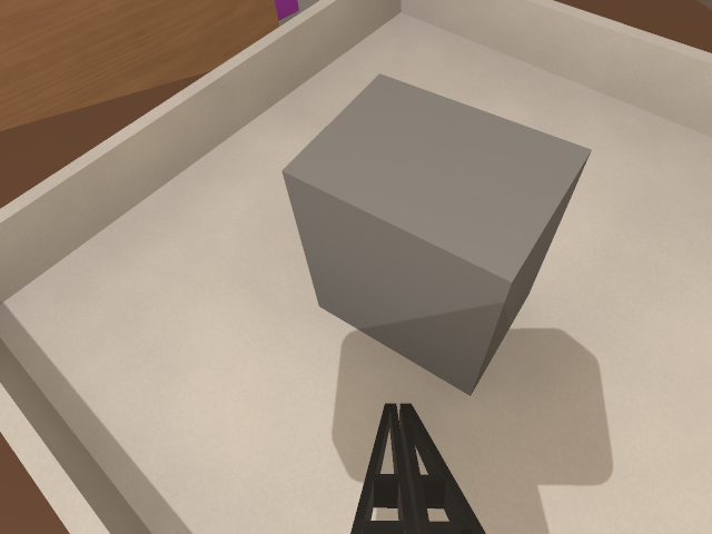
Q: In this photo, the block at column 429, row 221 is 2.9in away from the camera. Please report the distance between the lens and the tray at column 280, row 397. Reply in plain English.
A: The distance between the lens and the tray at column 280, row 397 is 4.3in.
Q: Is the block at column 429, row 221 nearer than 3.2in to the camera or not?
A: yes
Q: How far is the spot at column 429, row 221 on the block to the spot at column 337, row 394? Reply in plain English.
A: From the spot at column 429, row 221 on the block to the spot at column 337, row 394 it is 2in.
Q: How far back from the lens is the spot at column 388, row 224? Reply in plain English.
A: Relative to the camera, the spot at column 388, row 224 sits at a depth of 2.9in.
